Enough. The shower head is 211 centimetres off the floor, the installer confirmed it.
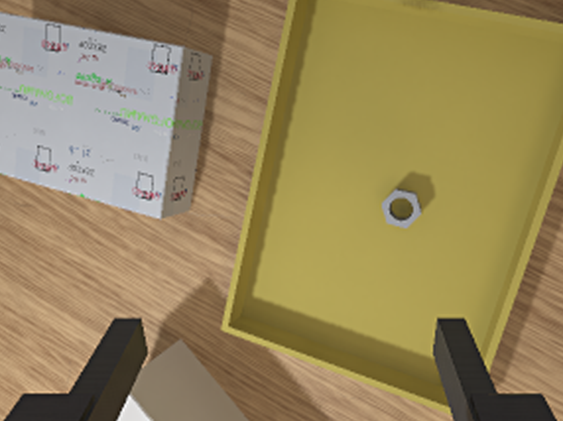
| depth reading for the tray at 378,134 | 27 centimetres. |
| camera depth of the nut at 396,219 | 26 centimetres. |
